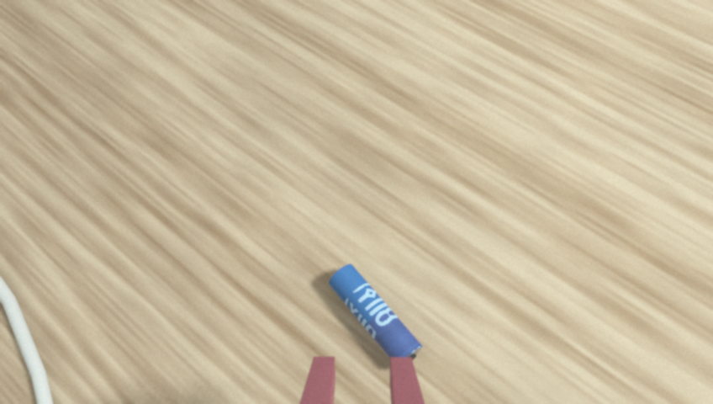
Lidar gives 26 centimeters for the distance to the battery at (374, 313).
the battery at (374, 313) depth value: 26 centimeters
